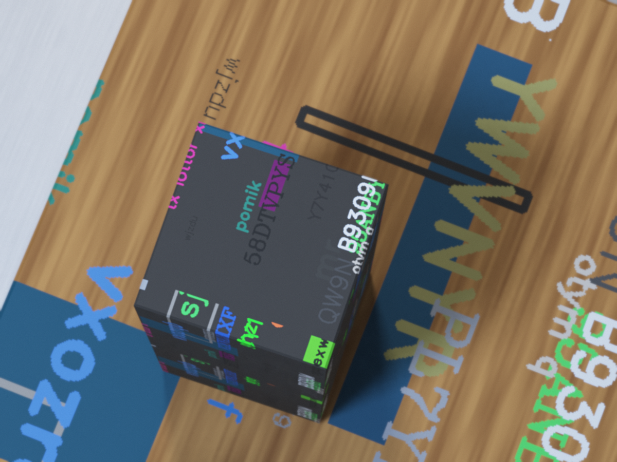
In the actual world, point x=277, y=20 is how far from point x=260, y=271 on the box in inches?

roughly 9.5 inches

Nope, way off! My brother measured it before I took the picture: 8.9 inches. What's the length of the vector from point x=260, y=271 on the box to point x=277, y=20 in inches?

8.9 inches

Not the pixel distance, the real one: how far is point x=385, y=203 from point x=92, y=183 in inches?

roughly 4.7 inches

